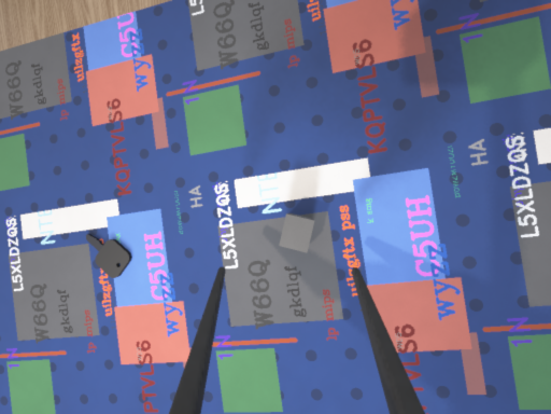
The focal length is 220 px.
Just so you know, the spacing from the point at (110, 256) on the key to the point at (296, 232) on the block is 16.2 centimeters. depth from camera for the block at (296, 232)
14.7 centimeters.
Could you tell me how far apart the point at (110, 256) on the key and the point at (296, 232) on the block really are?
16.2 centimeters.
